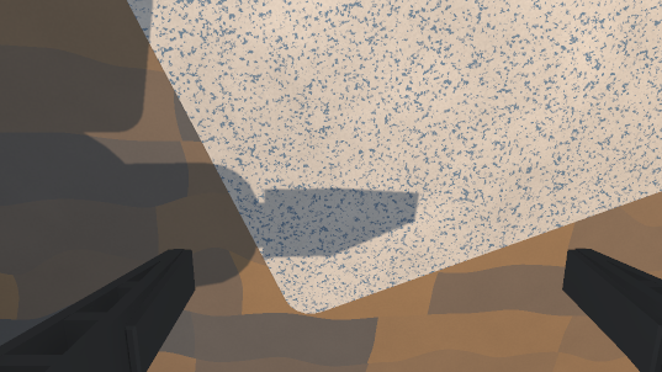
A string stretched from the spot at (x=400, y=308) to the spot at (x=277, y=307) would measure 5 cm.
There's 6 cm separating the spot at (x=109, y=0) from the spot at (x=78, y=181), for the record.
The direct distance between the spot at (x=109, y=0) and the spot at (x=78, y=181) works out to 6 cm.
